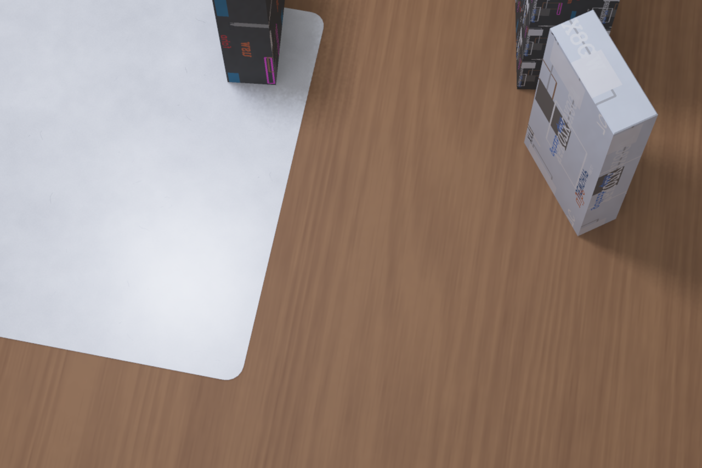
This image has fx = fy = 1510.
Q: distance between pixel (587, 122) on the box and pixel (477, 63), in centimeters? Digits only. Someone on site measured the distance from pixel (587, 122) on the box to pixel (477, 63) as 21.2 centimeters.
21.2
